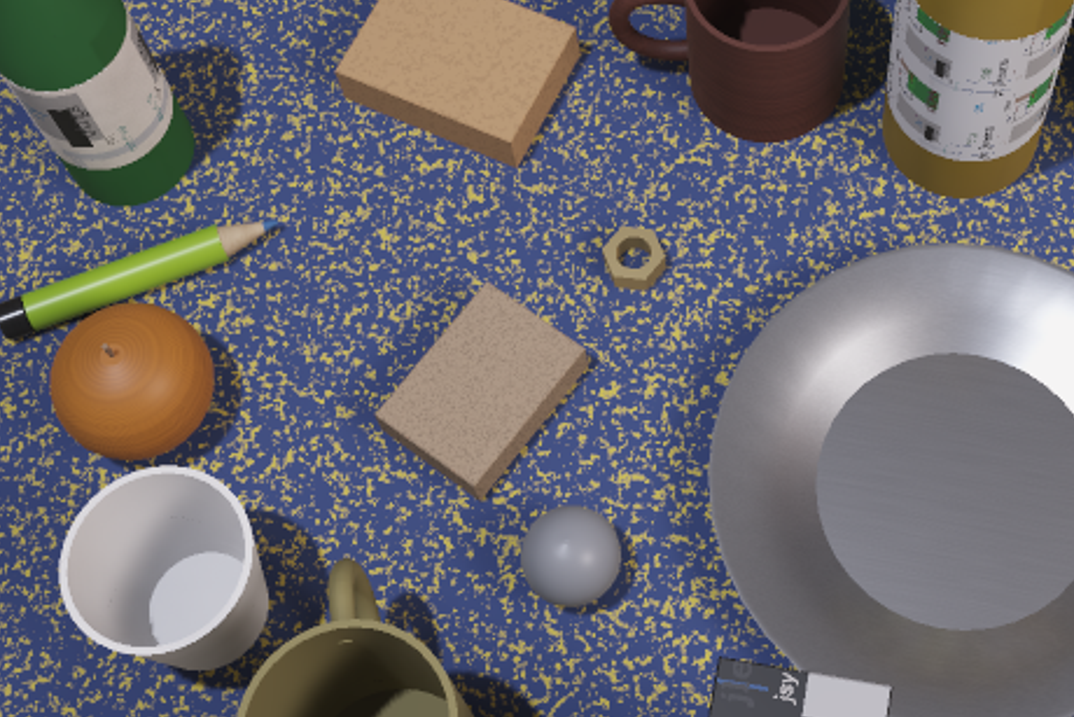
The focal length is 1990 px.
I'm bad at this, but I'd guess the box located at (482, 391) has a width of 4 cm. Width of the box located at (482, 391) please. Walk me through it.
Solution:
Depth: about 88.4 cm
Endpoints: (426, 459), (538, 318)
Span in pixels = sqrt((538 - 426)^2 + (459 - 318)^2) = 180 px
Actual span = depth * span in pixels / focal length = 88.4 * 180 / 1990 = 8.0 cm
